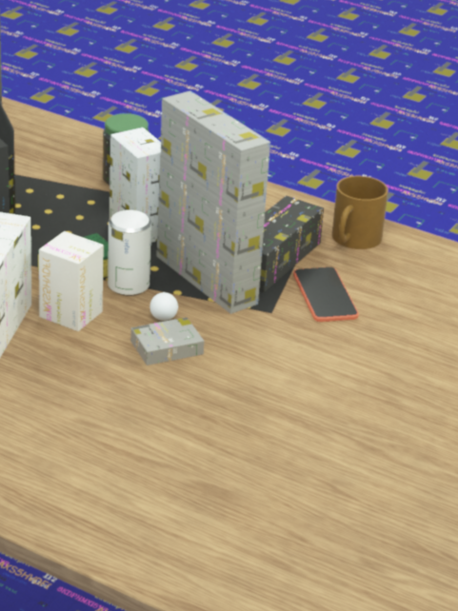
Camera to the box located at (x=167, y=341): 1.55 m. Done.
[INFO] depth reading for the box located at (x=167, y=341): 1.55 m
